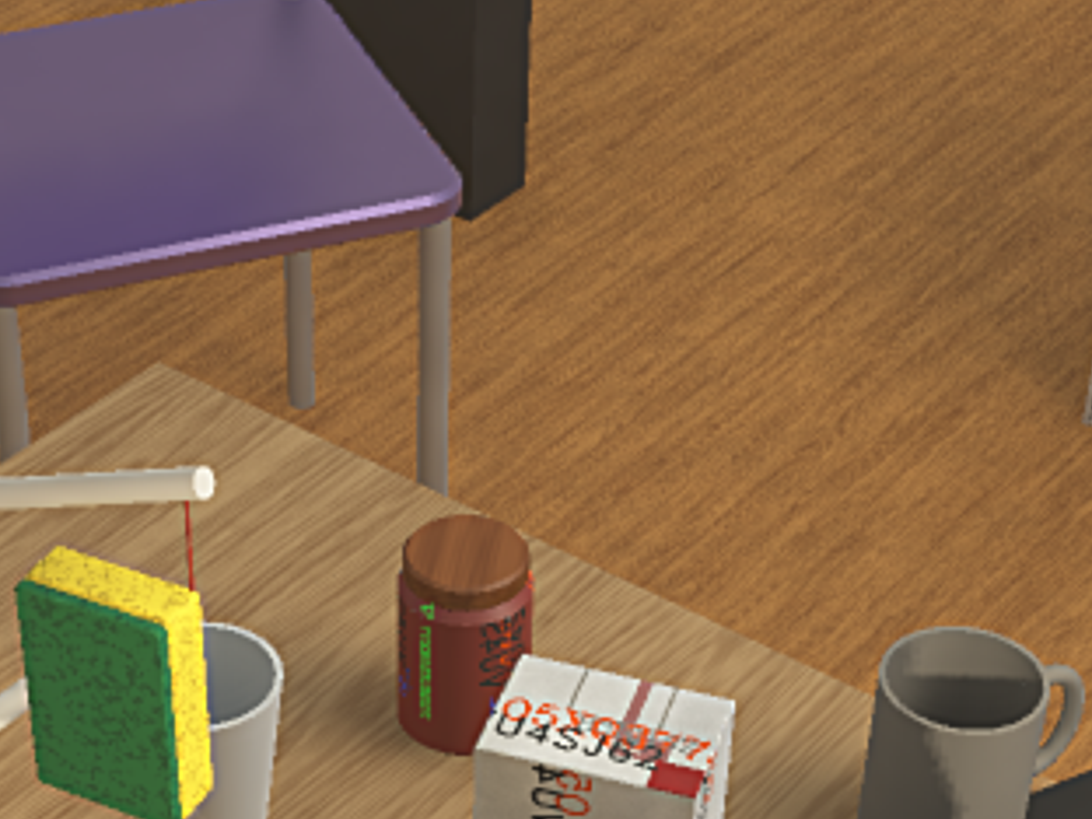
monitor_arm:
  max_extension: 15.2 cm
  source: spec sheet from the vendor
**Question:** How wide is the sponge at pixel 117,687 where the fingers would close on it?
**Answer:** Roughly 7 cm

